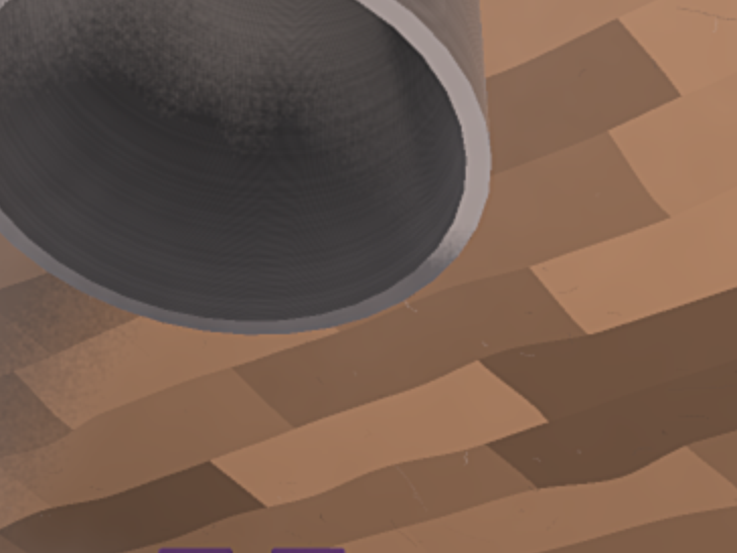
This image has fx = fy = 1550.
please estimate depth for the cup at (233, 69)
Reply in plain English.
Approximately 9.7 in.
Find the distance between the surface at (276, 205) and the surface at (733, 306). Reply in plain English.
That's roughly 6.6 in.
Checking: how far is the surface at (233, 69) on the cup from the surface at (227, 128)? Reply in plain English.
~0.5 in
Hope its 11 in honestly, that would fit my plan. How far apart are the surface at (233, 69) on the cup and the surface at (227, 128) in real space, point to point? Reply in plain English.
I'd say 0.5 in.
